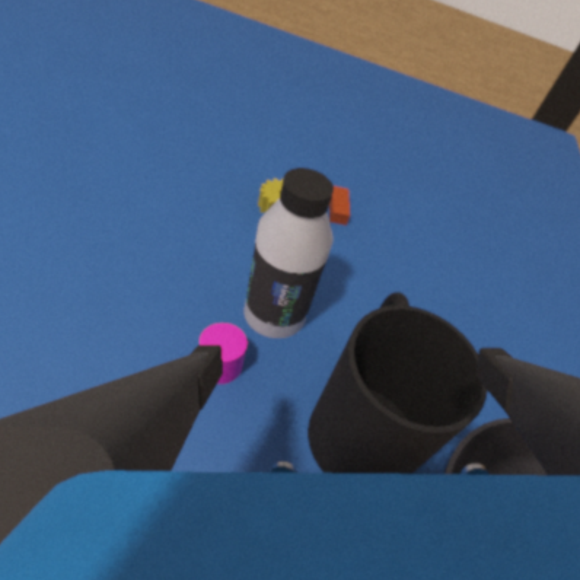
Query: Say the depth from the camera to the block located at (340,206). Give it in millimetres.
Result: It's about 440 mm away.
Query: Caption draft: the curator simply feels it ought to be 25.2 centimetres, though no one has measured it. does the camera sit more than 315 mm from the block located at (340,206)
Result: yes
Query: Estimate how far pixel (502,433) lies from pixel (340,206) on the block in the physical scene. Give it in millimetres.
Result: About 254 mm.
